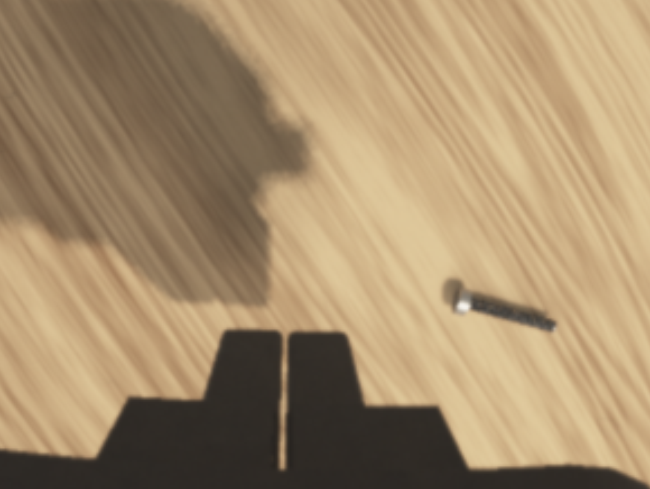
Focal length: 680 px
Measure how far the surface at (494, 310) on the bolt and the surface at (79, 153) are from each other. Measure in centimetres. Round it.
Around 12 cm, point to point.

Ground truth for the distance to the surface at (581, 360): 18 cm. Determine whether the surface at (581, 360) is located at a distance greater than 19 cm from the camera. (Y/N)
N

